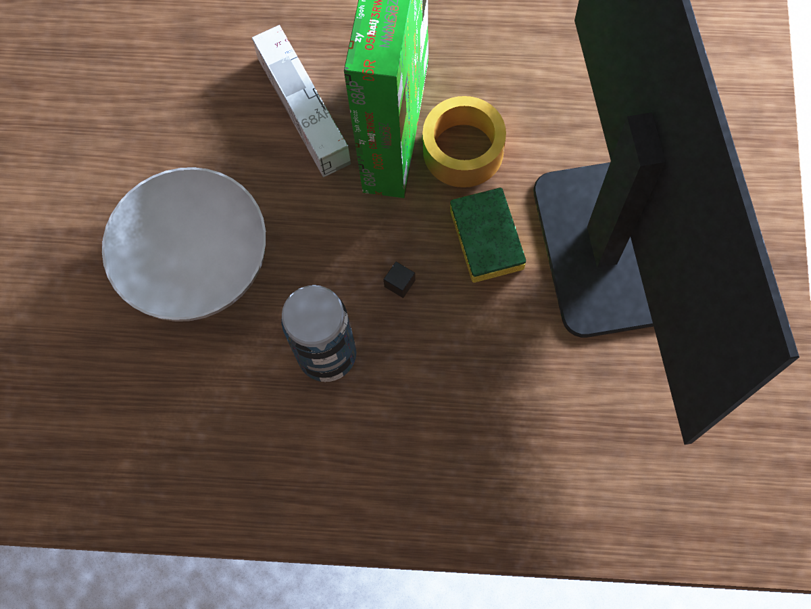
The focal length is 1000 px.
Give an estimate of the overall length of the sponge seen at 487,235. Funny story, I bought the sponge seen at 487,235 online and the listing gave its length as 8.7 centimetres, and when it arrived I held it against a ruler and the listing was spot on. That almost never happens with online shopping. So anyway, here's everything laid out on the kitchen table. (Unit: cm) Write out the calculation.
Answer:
True size ~ 8.7 cm (as stated)
Answer: 8.7 cm
